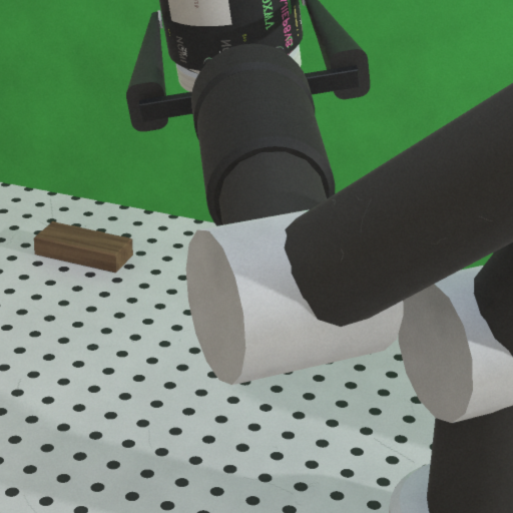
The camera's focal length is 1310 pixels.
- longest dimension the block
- My estimate is 0.061 m.
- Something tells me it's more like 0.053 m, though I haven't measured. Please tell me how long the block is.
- It's 0.061 m long.
